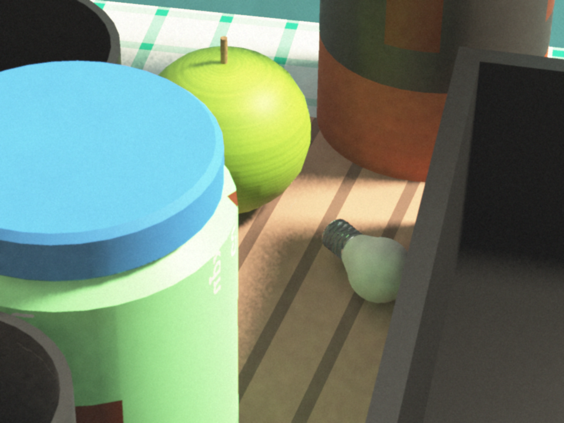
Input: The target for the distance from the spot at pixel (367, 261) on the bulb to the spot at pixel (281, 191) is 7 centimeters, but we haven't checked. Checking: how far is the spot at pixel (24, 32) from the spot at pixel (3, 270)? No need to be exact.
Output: 19 centimeters
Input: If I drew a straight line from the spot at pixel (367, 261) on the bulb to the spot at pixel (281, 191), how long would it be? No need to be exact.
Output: 5 centimeters
